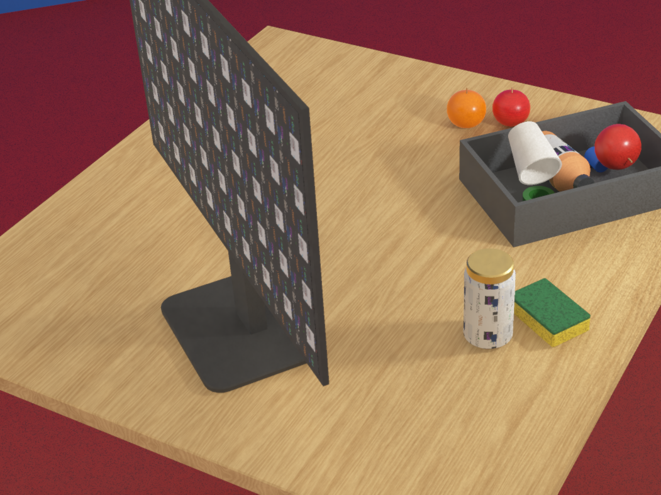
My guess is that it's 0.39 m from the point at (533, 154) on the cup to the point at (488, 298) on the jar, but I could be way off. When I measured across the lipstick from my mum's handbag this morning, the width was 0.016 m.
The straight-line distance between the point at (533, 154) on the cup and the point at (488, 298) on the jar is 0.33 m.
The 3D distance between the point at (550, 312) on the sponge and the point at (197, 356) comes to 0.48 m.
